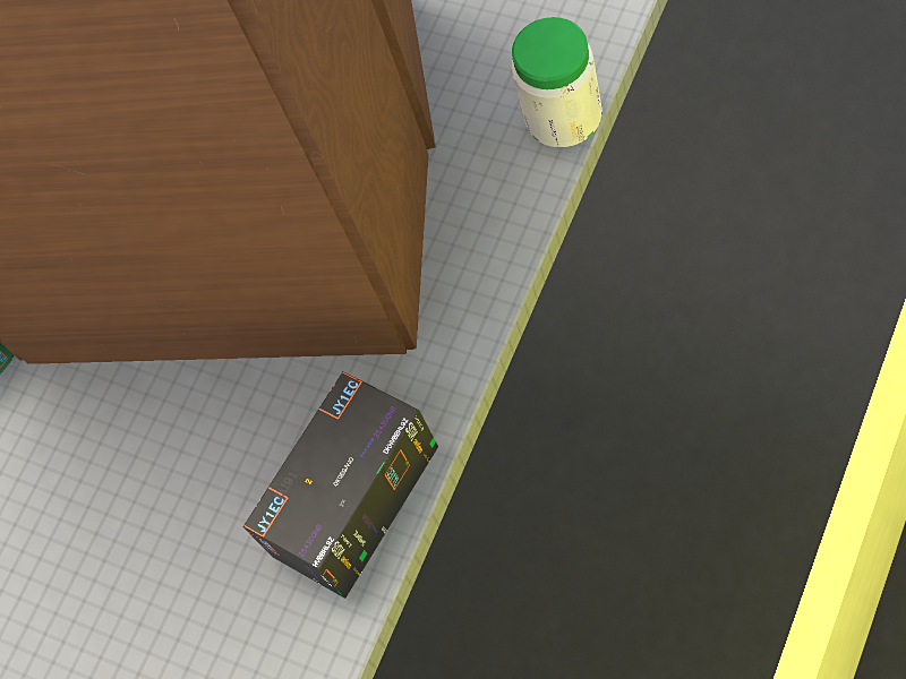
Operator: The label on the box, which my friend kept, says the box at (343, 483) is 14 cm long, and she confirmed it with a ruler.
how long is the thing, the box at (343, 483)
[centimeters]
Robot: 14
